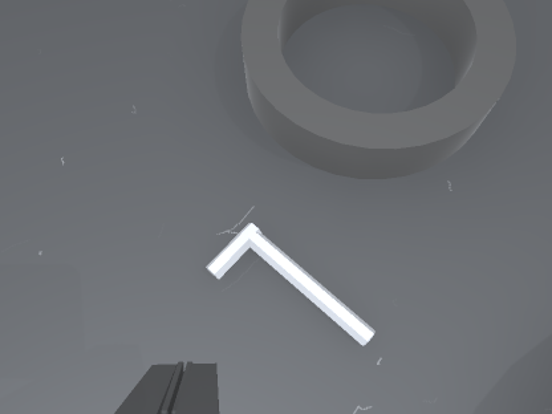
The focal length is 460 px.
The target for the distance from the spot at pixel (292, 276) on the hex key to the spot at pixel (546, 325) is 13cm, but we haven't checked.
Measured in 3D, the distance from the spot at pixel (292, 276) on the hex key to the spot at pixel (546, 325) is 8.9cm.
